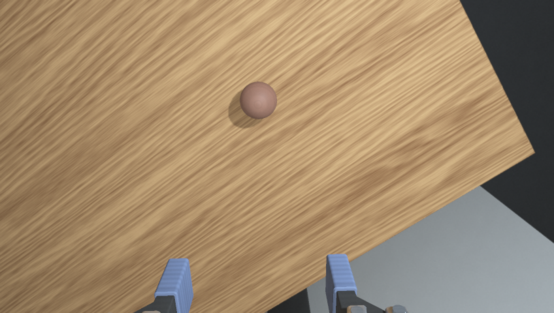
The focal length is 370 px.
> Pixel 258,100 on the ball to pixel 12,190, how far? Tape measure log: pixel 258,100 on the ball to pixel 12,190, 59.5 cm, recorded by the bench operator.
59.5 cm
